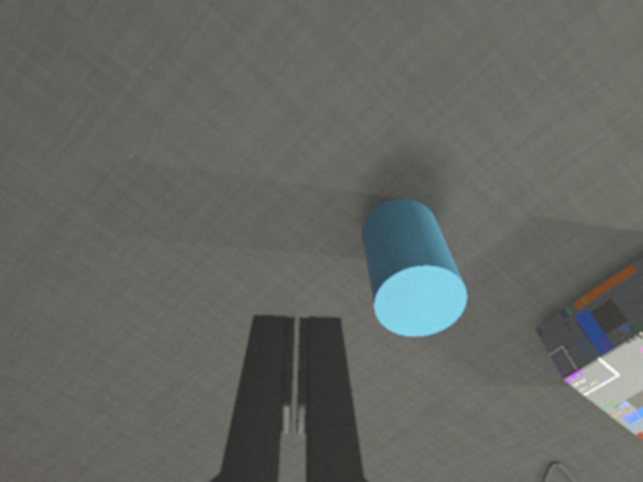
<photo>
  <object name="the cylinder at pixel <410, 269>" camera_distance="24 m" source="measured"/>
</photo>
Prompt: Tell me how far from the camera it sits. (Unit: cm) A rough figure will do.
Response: Roughly 24 cm. The 24 m figure must have the wrong number or unit.

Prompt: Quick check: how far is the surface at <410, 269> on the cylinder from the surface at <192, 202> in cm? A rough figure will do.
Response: Roughly 13 cm.

